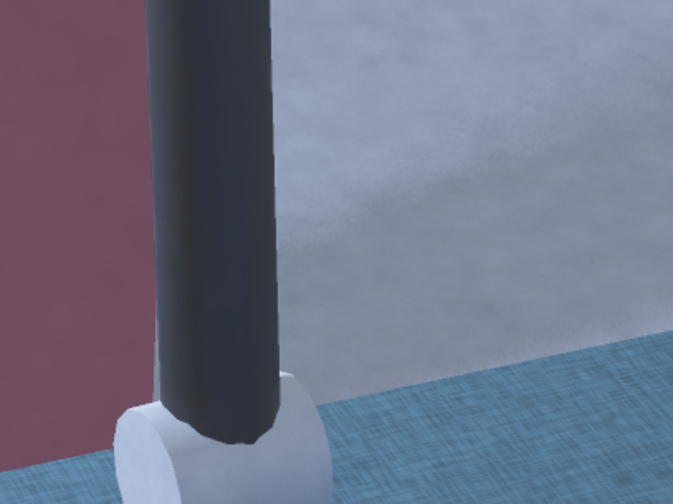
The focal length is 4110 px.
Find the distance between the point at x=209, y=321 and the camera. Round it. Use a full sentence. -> The point at x=209, y=321 sits 2.6 metres from the camera.
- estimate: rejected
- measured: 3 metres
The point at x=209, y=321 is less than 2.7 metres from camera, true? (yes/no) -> no
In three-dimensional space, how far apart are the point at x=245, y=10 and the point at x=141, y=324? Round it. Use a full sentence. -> The distance from the point at x=245, y=10 to the point at x=141, y=324 is 1.5 metres.
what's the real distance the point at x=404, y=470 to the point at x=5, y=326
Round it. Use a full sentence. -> A string stretched from the point at x=404, y=470 to the point at x=5, y=326 would measure 1.1 metres.
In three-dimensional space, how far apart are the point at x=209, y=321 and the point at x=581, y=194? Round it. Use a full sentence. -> From the point at x=209, y=321 to the point at x=581, y=194 it is 2.7 metres.
